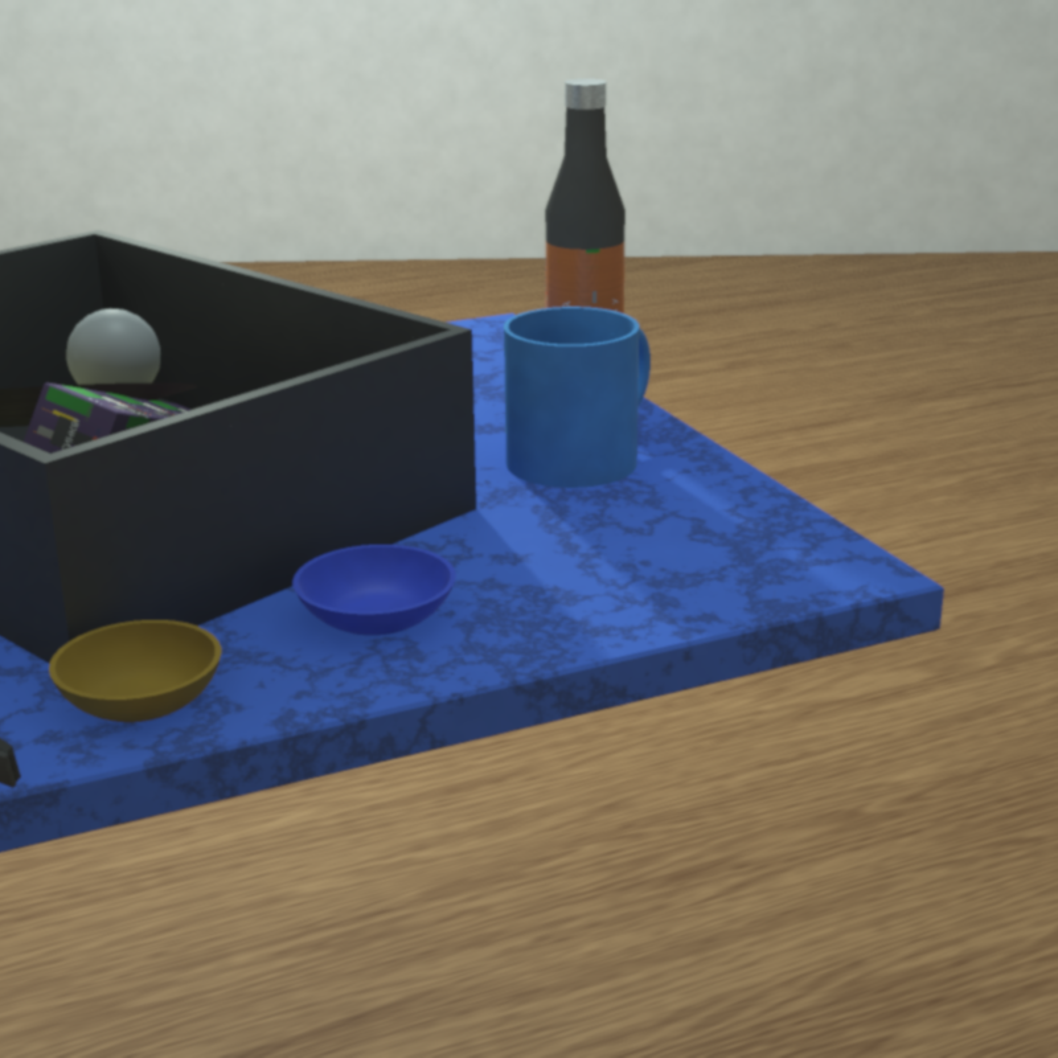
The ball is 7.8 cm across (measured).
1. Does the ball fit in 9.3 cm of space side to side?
Yes.
